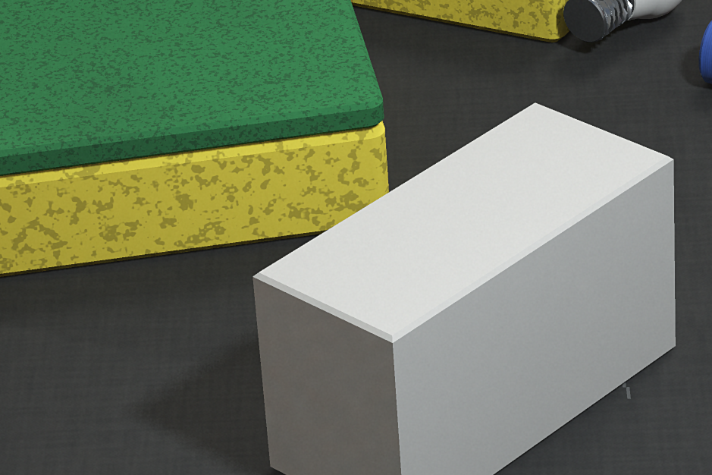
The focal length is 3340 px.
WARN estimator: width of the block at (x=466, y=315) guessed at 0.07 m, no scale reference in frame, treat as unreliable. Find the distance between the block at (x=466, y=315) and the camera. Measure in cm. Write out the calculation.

Real size ≈ 5.5 cm
Endpoints: (387, 193), (555, 430)
Size in the image = √((555 − 387)² + (430 − 193)²) = 291 px
Distance = focal length × real size / size in the image = 3340 × 5.5 / 291 = 63.1 cm
